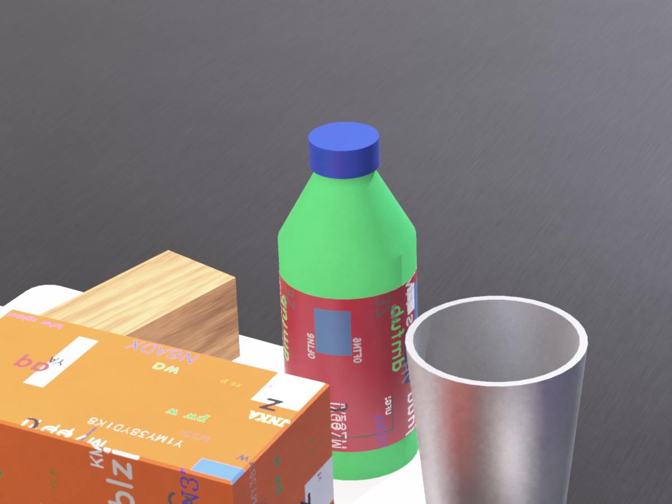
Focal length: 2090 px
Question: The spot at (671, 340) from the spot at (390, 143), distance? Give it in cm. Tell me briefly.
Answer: ~28 centimeters

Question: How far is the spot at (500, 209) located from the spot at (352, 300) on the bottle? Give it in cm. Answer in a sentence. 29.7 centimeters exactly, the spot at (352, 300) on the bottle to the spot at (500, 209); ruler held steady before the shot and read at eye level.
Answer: I get 29.7 centimeters.

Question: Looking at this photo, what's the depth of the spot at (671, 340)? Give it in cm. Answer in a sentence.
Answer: It's 103.1 centimeters away.

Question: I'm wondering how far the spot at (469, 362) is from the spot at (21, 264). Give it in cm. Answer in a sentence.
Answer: I get 36 centimeters.

